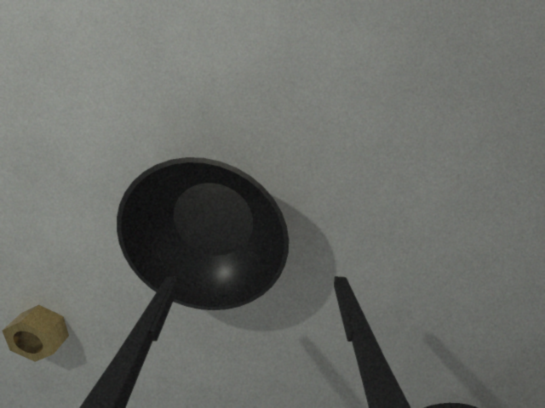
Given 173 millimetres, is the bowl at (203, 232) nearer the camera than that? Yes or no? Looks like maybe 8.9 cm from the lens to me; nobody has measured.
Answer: No
